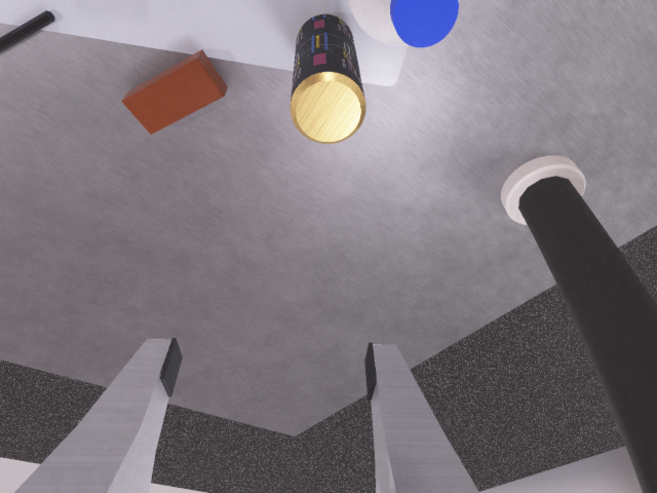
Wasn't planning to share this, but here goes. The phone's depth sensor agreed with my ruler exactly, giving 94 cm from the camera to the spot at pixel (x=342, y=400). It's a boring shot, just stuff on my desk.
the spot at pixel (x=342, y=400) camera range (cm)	94
